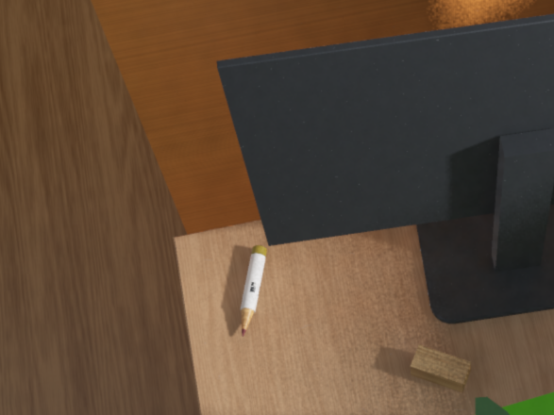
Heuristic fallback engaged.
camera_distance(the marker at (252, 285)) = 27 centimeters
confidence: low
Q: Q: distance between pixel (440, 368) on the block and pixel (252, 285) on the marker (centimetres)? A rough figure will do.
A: 25 centimeters
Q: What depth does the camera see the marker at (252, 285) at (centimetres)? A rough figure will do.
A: 150 centimeters
